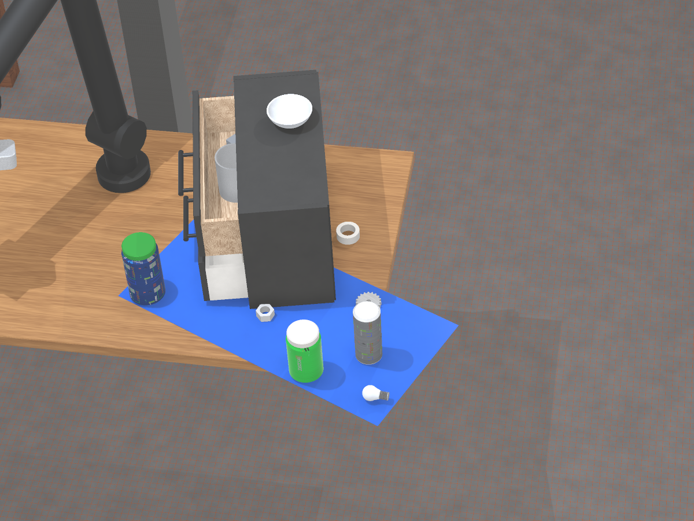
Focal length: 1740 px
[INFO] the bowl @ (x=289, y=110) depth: 3.49 meters
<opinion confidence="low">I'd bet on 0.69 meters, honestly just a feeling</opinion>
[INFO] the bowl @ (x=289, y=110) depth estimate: 3.49 meters
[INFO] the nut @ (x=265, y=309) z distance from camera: 3.49 meters
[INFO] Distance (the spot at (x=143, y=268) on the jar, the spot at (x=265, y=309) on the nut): 0.26 meters
